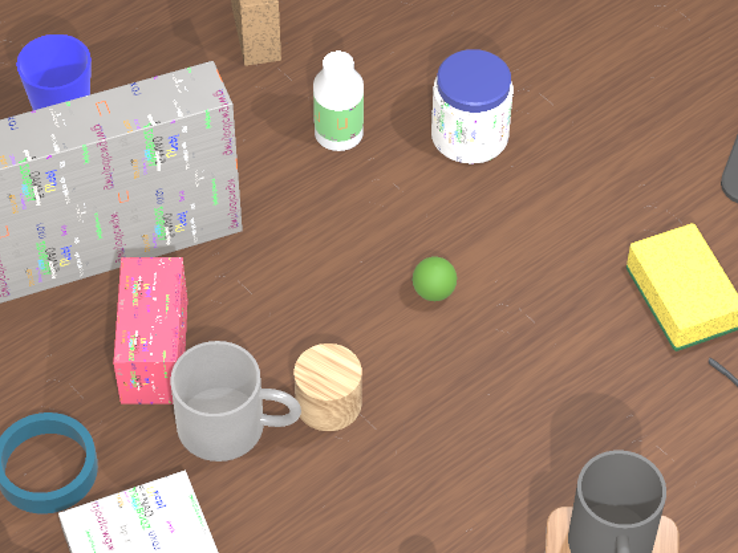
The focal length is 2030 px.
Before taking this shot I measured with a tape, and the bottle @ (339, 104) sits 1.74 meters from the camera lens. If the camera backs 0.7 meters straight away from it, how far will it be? 2.44 meters.
